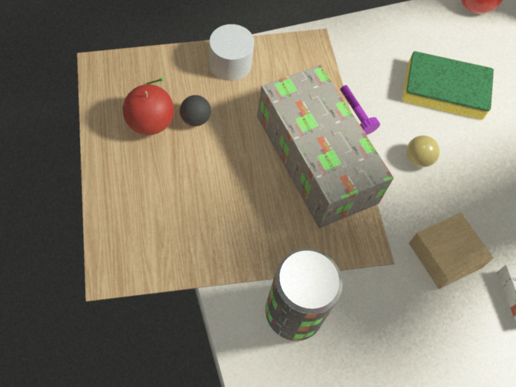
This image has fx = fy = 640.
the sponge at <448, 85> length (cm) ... 11.3
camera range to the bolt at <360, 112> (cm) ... 84.7
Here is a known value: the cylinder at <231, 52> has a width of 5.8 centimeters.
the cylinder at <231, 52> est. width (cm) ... 5.8
